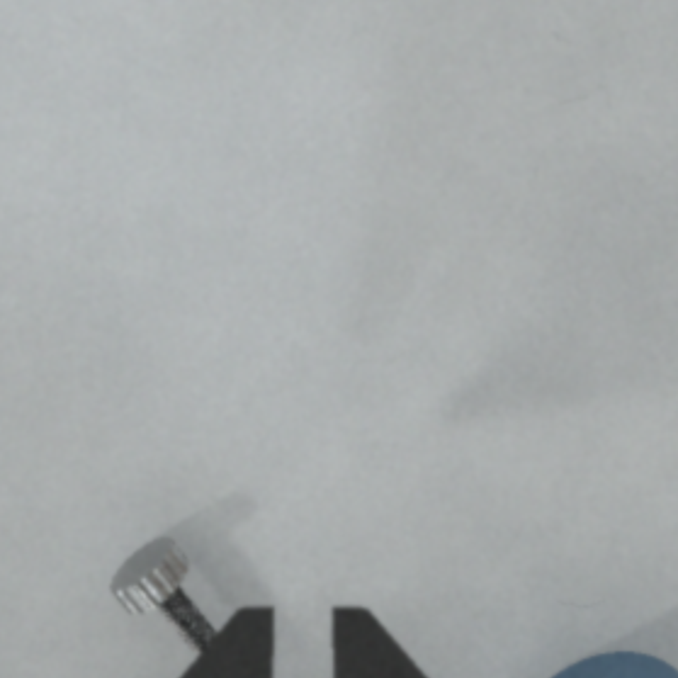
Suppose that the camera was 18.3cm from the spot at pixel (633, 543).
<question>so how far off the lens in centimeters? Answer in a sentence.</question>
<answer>I'll go with the given 18.3cm.</answer>
